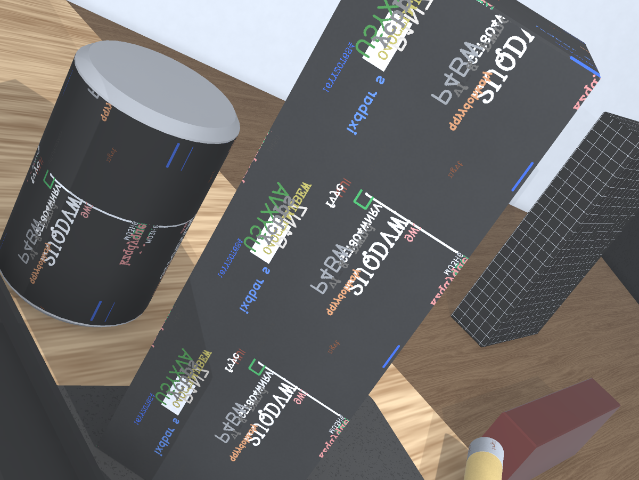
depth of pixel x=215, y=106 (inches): 13.4
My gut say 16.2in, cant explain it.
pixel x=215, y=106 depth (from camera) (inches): 13.4
